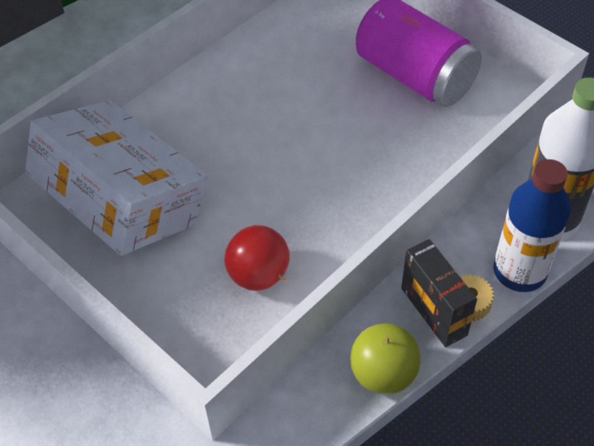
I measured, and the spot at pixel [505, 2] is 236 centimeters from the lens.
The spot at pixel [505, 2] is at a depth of 236 centimeters.
